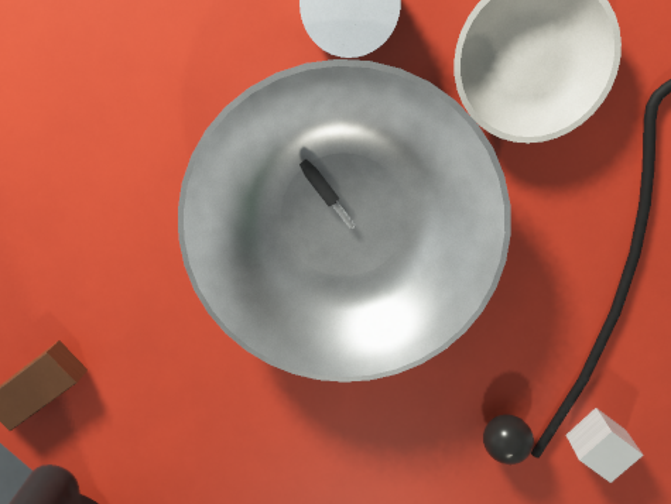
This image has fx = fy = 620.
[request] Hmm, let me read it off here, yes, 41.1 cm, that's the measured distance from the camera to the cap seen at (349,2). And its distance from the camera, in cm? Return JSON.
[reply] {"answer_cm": 41.1}
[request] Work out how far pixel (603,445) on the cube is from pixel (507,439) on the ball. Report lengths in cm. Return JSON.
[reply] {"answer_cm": 7.9}
